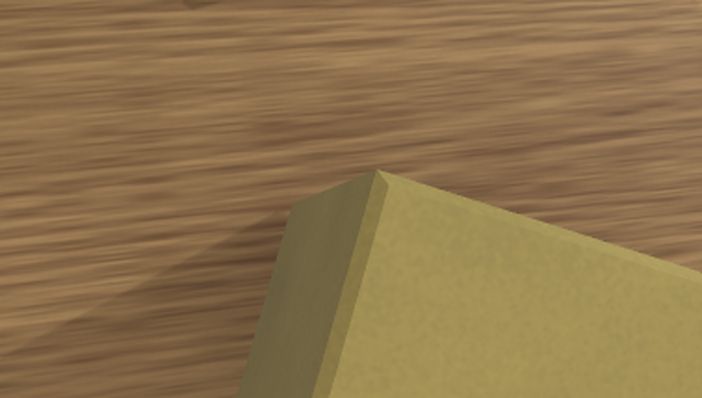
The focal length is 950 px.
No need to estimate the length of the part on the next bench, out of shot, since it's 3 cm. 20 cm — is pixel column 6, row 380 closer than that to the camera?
Yes
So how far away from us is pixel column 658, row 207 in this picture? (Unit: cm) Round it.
16 cm
